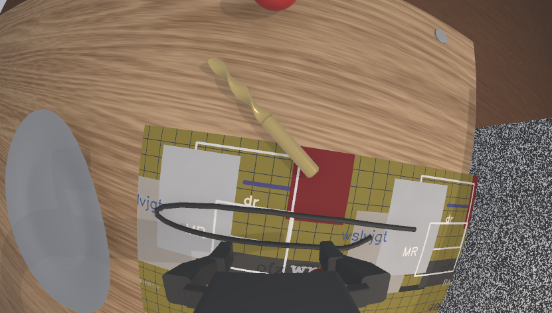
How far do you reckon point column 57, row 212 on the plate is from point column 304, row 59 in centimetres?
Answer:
The Euclidean distance from point column 57, row 212 on the plate to point column 304, row 59 measures 32.9 cm.
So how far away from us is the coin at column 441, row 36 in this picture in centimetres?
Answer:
Along the camera's viewing axis, the coin at column 441, row 36 is 17.8 cm out.
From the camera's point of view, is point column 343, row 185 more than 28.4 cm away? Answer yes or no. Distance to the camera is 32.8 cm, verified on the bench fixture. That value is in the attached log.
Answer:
Yes.
